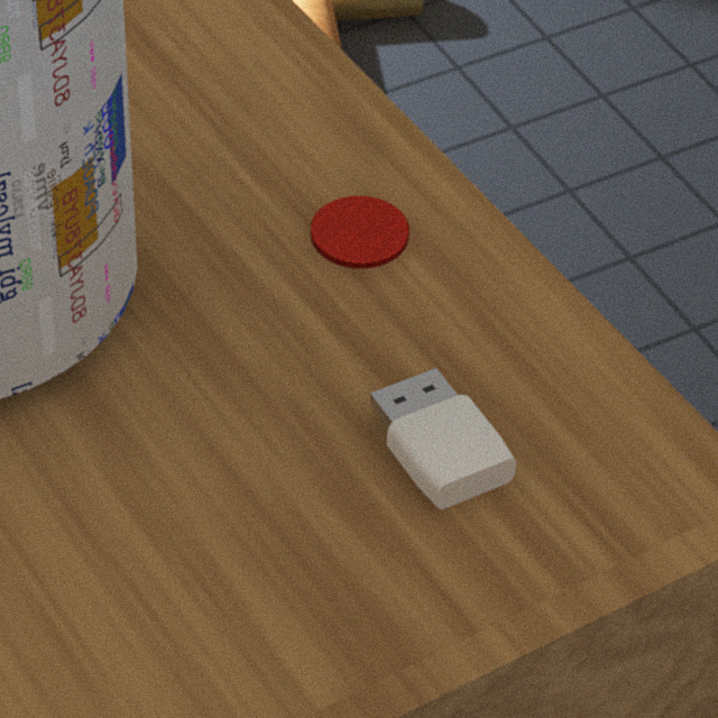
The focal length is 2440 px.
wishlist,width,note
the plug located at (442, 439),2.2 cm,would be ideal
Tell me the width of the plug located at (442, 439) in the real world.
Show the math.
Depth ≈ 44.2 cm
Edge pixels: (403, 465), (478, 408)
Size in the image = √((478 - 403)² + (465 - 408)²) = 94 px
Real size = depth × size in the image / focal length = 44.2 × 94 / 2440 = 1.7 cm
